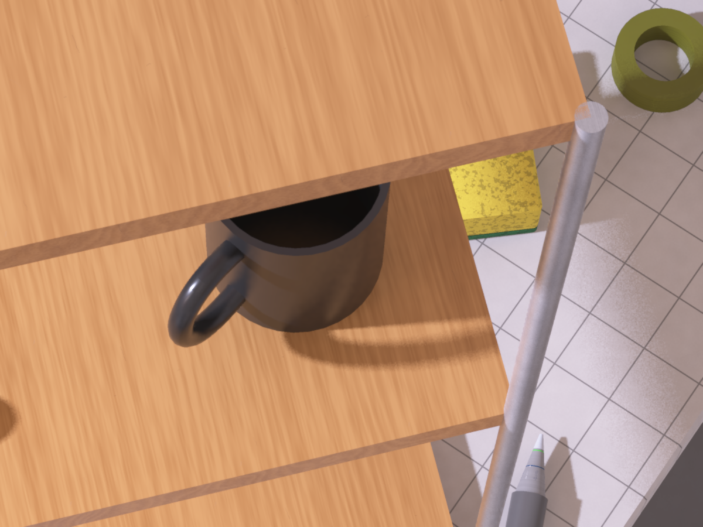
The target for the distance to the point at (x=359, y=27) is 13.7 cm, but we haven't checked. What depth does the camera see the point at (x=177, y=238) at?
124.6 cm

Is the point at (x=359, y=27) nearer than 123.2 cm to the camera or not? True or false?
true

